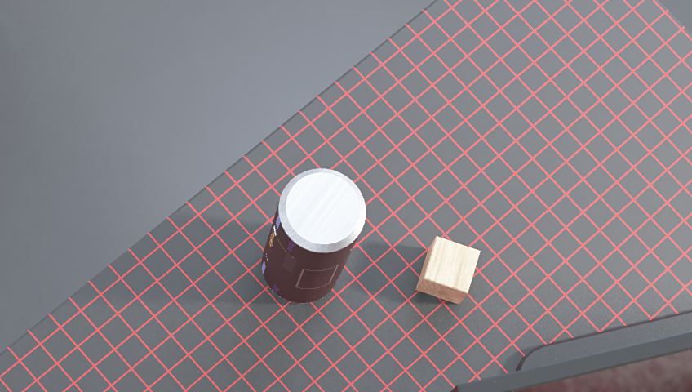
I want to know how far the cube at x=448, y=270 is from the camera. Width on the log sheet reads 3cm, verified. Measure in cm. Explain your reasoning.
Real span = 3.0 cm (your figure)
Opposite edges: (425, 262), (472, 278)
Span in pixels = sqrt((472 - 425)^2 + (278 - 262)^2) = 50 px
Focal length ≈ 1790 px
Depth = focal length * real span / span in pixels = 1790 * 3.0 / 50 = 107.4 cm
